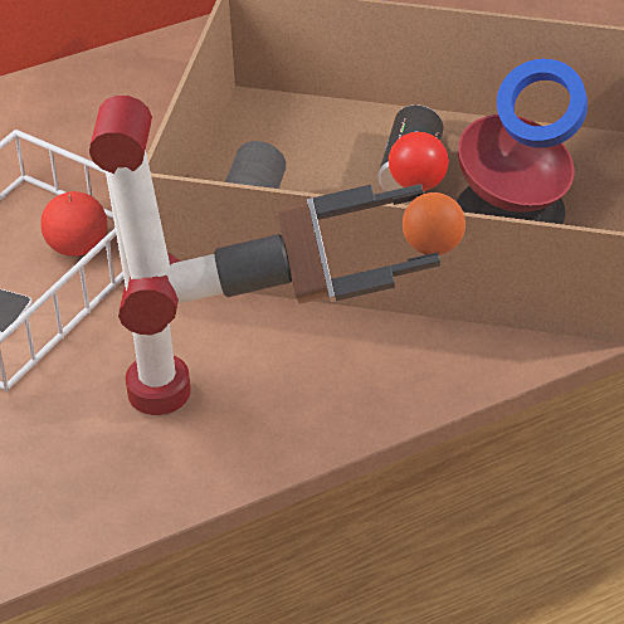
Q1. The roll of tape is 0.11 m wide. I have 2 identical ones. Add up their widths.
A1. 0.22 m

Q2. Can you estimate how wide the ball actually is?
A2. 0.06 m

